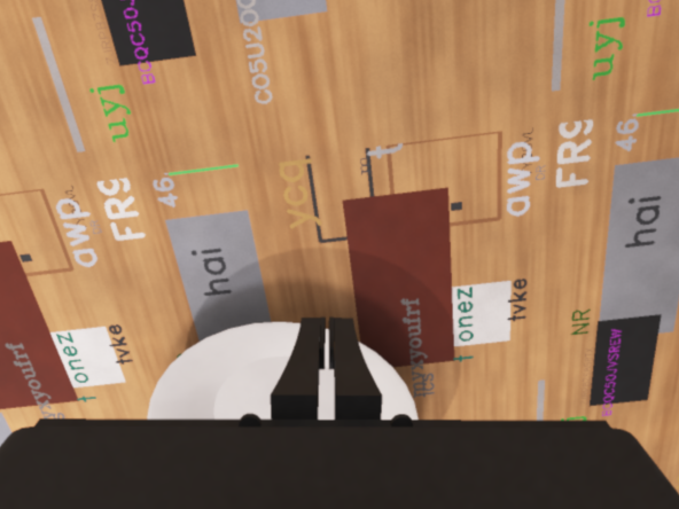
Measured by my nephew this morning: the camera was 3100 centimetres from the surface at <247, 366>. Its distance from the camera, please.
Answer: 3100 centimetres can't be right. It looks like about 31.8 centimetres.
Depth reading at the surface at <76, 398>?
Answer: 33.3 centimetres
